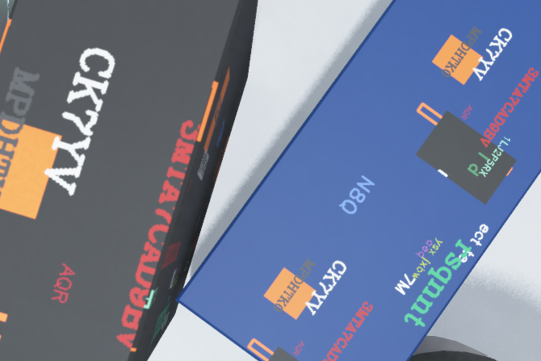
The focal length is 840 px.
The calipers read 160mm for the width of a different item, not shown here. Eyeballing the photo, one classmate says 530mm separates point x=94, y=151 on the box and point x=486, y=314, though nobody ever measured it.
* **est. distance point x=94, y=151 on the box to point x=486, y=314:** 211mm.
